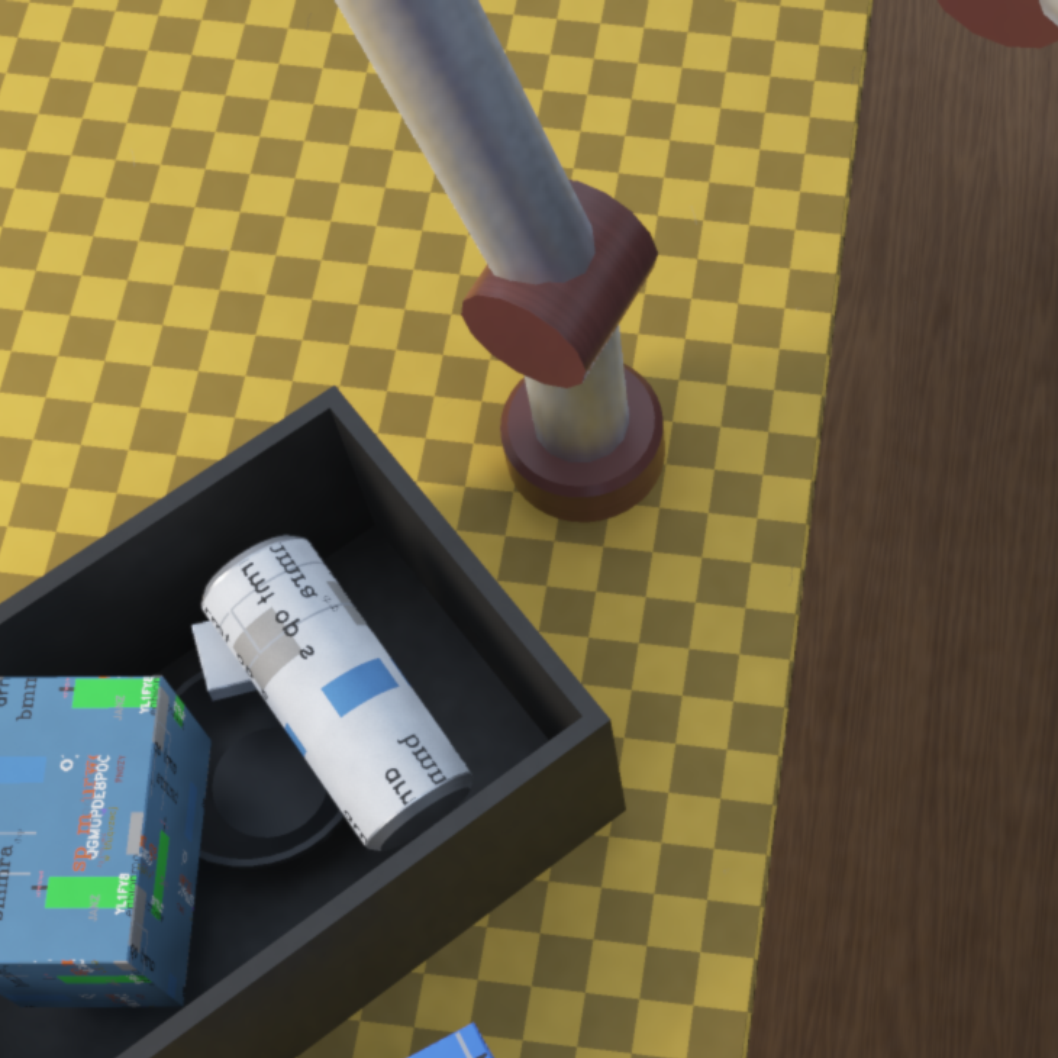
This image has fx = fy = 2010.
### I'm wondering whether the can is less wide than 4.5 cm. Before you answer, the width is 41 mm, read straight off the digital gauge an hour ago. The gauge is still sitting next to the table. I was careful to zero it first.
Yep

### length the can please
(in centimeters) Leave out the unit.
11

